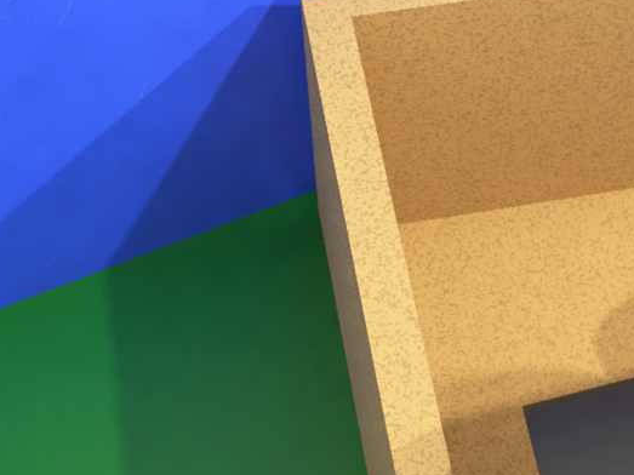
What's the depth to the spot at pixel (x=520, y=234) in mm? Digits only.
532

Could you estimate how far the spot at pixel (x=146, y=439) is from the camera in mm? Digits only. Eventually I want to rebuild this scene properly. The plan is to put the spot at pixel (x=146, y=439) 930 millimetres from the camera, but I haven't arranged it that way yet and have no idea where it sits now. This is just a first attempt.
499

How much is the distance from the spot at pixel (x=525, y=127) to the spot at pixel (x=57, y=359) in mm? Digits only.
180

